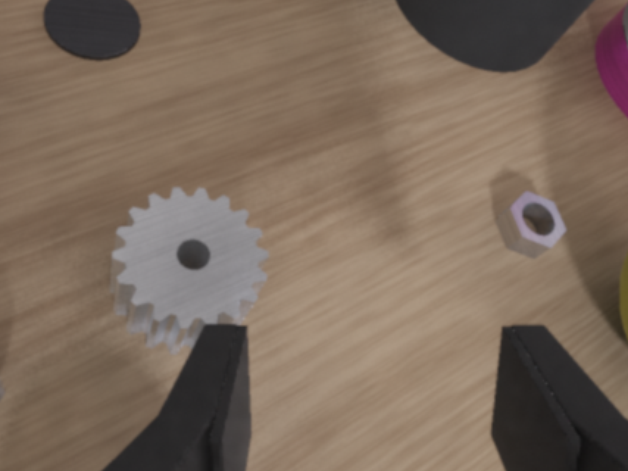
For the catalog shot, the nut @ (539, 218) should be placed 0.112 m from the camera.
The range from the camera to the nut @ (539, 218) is 0.194 m.
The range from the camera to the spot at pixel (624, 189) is 0.216 m.
